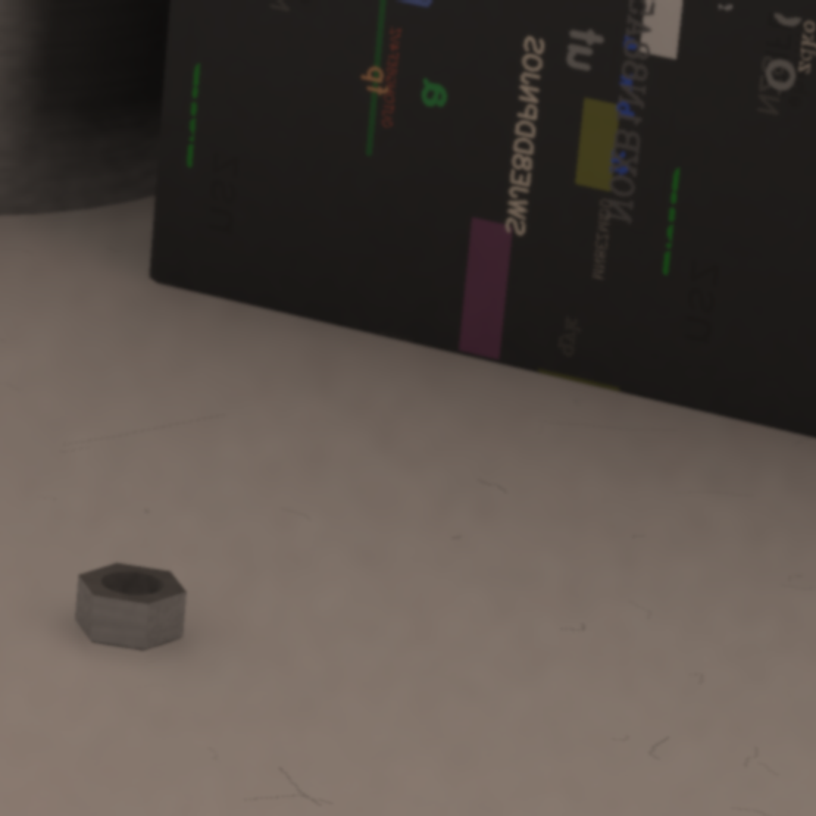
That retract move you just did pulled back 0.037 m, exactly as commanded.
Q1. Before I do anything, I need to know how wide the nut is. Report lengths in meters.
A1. 0.011 m

